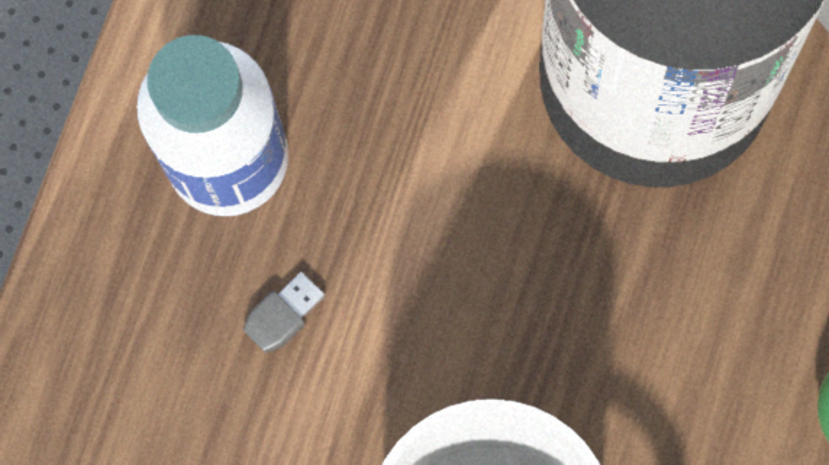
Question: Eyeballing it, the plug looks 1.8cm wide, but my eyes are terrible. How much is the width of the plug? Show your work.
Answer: Distance ≈ 79.8 cm
Endpoints: (266, 295), (300, 329)
Apparent size = sqrt((300 - 266)^2 + (329 - 295)^2) = 48 px
Focal length ≈ 2220 px
Real size = distance * apparent size / focal length = 79.8 * 48 / 2220 = 1.7 cm
